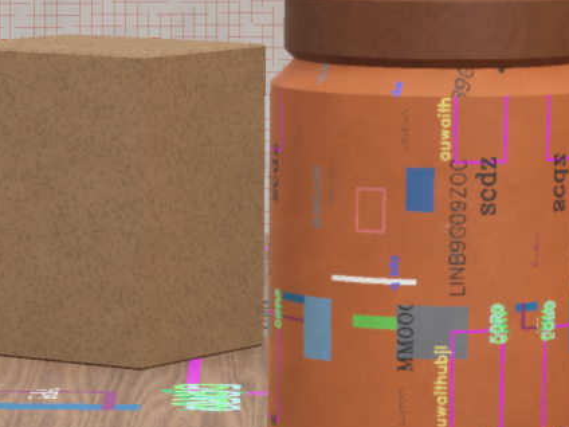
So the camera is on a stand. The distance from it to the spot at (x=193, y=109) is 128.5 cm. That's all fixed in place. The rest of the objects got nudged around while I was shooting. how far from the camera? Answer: 128.5 cm
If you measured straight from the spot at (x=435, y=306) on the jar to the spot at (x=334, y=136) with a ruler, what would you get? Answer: about 4 cm
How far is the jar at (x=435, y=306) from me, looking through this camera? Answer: about 87.5 cm
